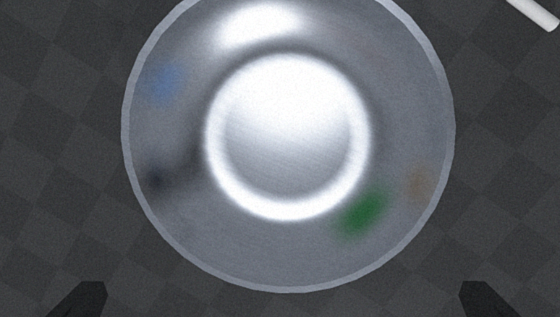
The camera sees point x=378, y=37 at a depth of 14.7cm.
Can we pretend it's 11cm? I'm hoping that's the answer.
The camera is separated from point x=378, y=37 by 14.7cm.
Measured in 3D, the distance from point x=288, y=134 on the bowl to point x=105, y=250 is 10.3cm.
